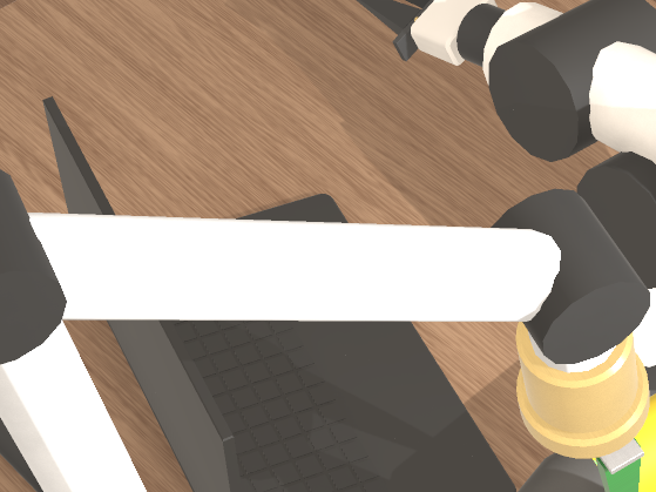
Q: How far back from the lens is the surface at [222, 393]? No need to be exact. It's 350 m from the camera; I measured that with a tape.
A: I think there's been a mix-up: it looks like 1.54 m, not 350 m.
